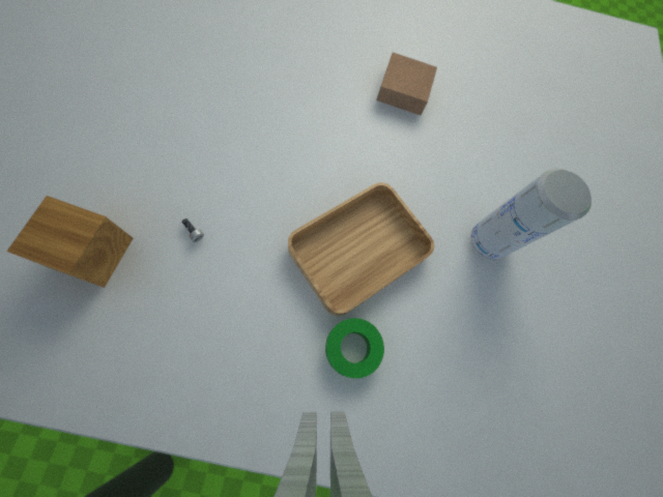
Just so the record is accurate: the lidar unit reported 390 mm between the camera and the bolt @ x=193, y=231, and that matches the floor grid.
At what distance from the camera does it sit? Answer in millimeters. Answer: 390
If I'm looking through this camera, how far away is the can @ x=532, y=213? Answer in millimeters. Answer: 326
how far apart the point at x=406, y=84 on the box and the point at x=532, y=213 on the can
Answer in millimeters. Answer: 259
